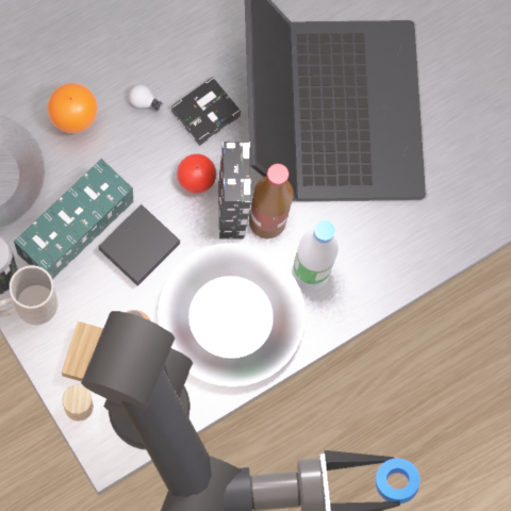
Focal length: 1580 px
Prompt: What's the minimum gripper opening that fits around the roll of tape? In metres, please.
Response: 0.06 m.

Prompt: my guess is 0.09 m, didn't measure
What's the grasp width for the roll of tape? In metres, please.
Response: 0.06 m.

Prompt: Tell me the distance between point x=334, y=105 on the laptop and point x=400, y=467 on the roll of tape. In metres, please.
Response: 0.64 m.

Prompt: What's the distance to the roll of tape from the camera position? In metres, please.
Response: 2.23 m.

